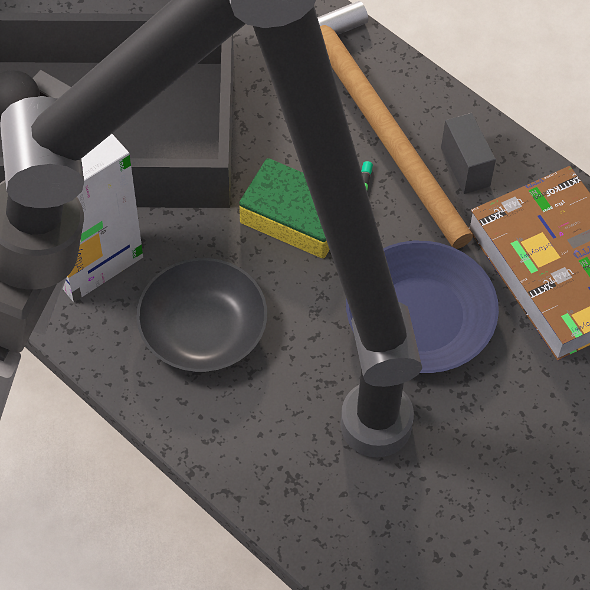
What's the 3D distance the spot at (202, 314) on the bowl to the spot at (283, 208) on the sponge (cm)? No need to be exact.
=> about 14 cm
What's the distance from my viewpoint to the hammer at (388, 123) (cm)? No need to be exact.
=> about 173 cm
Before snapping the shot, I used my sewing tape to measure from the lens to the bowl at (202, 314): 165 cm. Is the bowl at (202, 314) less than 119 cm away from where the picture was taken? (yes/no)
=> no
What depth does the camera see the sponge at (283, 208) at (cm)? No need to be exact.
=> about 167 cm
